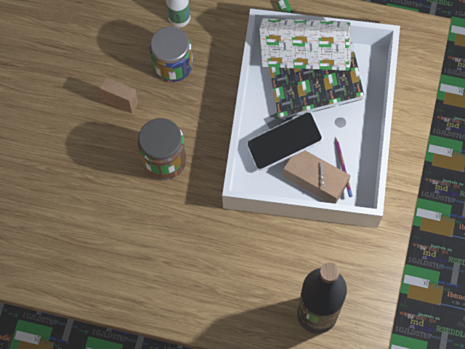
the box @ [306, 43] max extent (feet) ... 0.6
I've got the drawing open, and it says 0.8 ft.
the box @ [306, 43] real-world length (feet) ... 0.8
